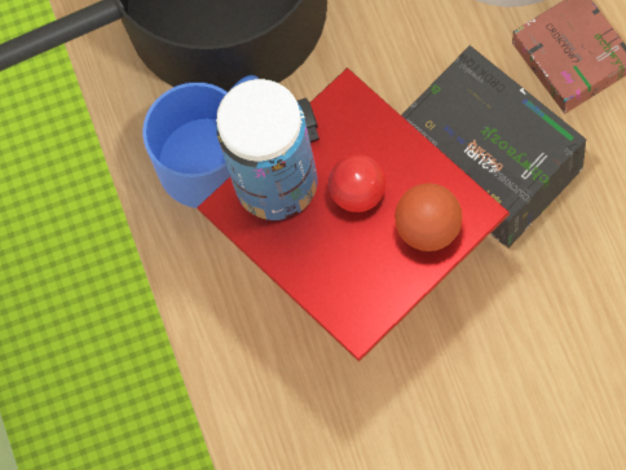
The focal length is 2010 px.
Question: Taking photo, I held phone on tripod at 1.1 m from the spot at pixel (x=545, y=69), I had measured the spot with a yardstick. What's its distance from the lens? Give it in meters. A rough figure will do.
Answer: 1.1 m

